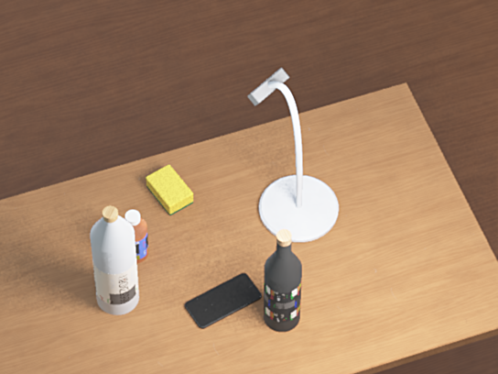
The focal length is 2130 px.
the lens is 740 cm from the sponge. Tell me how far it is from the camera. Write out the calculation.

Depth = 740.0 cm (from the question)
There's nothing to calculate: the depth is 740.0 cm.
